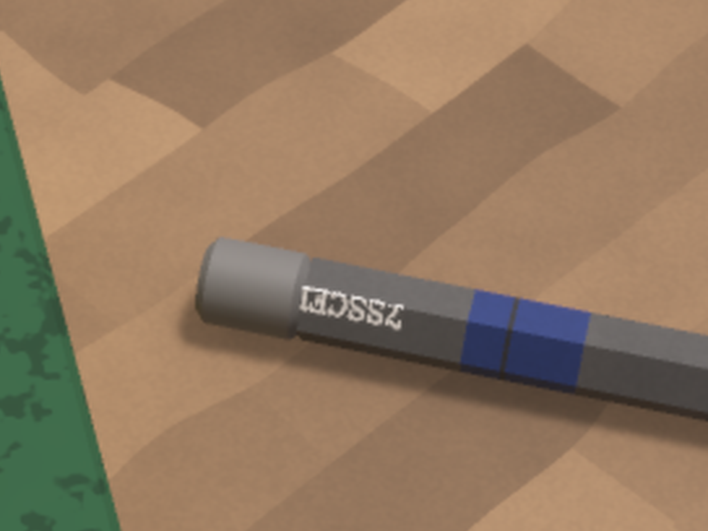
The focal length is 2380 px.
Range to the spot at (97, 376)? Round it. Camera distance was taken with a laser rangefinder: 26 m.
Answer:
That 26 m doesn't fit this picture. I'd estimate 26 cm.
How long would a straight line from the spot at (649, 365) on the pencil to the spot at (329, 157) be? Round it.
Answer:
They're about 5 cm apart.
